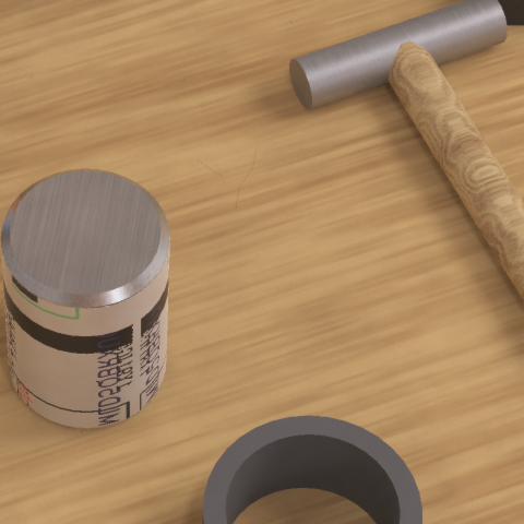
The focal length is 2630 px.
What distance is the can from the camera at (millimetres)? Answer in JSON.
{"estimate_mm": 1130}
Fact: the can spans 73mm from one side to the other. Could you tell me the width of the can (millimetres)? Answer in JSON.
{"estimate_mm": 73}
